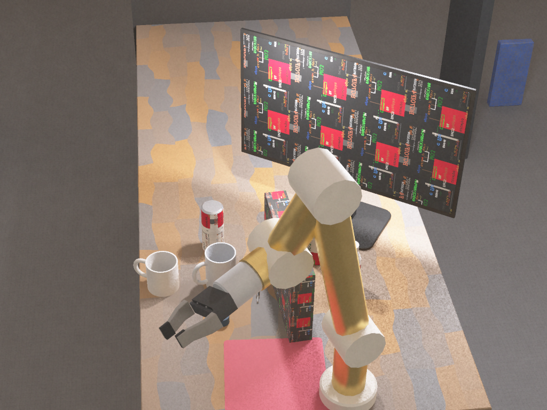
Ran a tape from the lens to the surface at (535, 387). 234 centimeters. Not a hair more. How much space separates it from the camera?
234 centimeters

